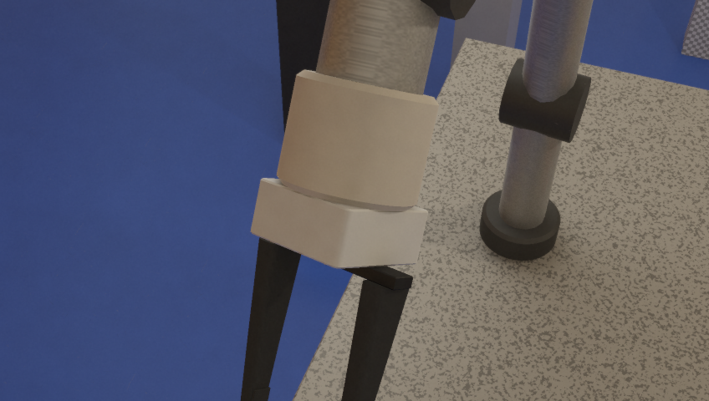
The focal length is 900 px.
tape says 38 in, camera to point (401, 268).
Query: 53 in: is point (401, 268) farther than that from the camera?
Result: No.
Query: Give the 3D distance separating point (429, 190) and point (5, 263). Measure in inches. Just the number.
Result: 51
